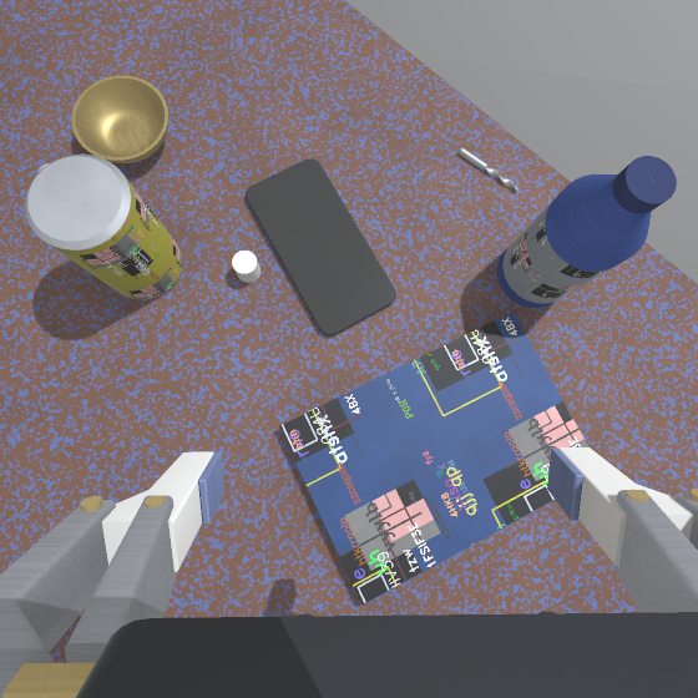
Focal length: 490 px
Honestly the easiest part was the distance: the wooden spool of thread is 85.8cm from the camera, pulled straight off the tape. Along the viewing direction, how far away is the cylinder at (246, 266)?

40.6cm.

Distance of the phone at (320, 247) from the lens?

42.9cm.

